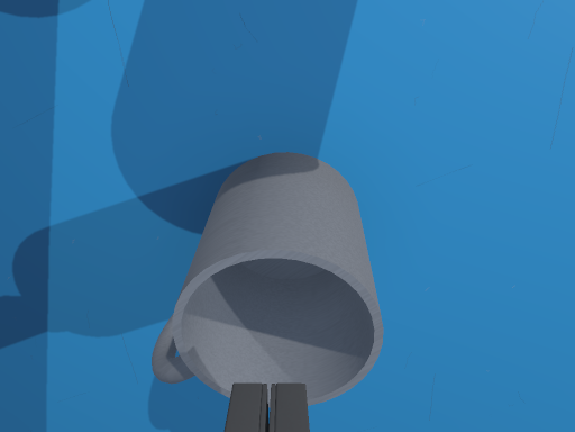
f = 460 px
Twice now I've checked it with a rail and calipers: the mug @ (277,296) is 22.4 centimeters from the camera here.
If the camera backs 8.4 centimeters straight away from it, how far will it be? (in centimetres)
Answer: 30.8
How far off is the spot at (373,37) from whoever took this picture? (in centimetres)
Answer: 18.2
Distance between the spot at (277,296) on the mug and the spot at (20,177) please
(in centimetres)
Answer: 13.5
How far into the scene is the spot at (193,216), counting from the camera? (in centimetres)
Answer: 22.5
